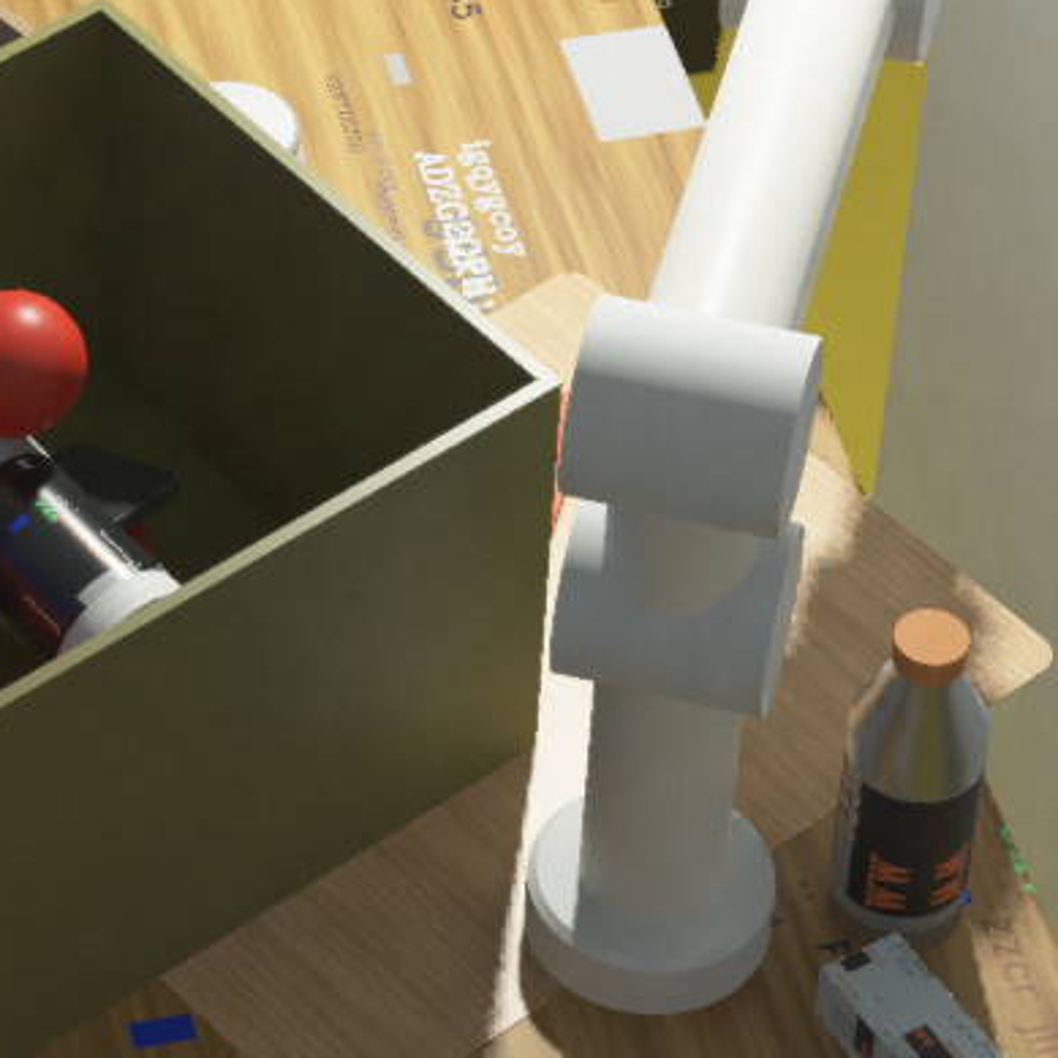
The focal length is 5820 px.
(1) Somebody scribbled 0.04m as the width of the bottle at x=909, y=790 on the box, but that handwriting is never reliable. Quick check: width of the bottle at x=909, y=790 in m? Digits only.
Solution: 0.05
